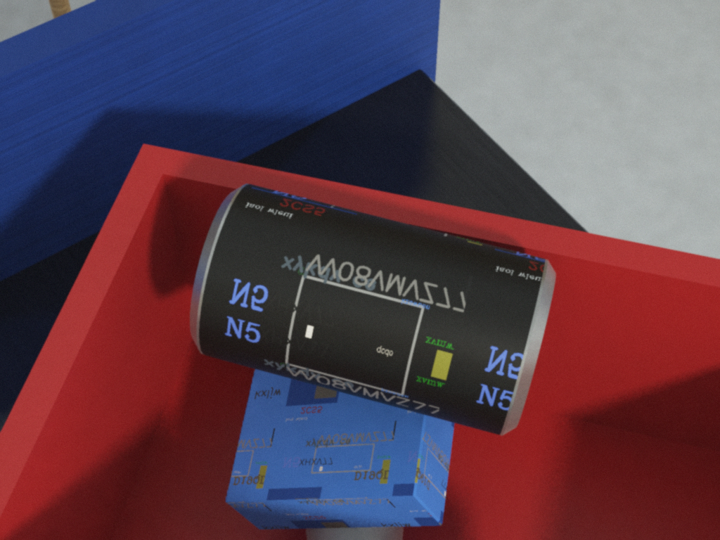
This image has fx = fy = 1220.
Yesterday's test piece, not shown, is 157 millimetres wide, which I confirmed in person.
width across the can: 64 millimetres
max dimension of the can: 121 millimetres
